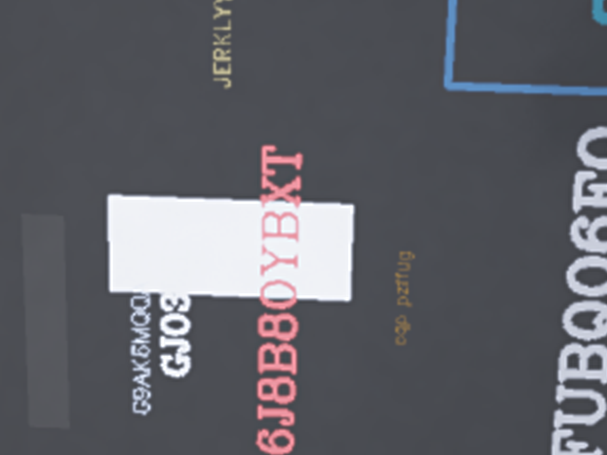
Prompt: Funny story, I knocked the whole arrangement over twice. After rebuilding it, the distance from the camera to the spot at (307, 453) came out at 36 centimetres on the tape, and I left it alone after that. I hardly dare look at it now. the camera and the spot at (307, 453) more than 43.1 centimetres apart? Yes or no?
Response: no

